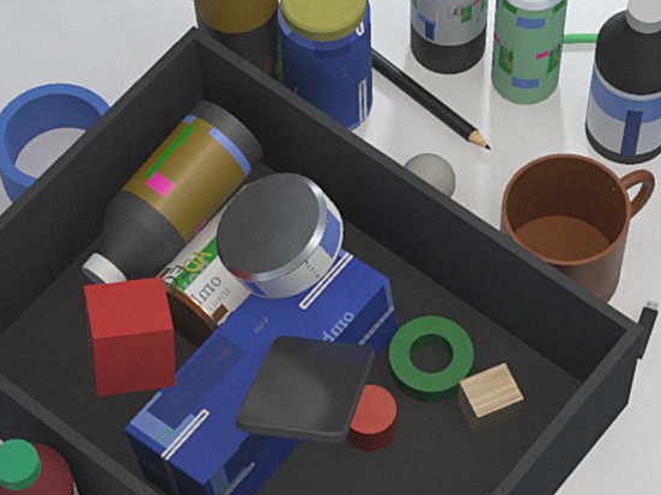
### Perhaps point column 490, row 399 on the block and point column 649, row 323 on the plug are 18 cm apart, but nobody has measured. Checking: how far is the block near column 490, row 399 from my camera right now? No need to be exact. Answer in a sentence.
The z-distance from the camera to the block near column 490, row 399 is 148 cm.

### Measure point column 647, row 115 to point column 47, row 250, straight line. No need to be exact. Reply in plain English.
Straight-line distance, point column 647, row 115 to point column 47, row 250: 45 cm.

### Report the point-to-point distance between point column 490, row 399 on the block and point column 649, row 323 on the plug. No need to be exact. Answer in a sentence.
The Euclidean distance from point column 490, row 399 on the block to point column 649, row 323 on the plug measures 15 cm.

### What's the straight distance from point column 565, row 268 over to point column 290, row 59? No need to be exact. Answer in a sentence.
The vector from point column 565, row 268 to point column 290, row 59 has a length of 26 cm.

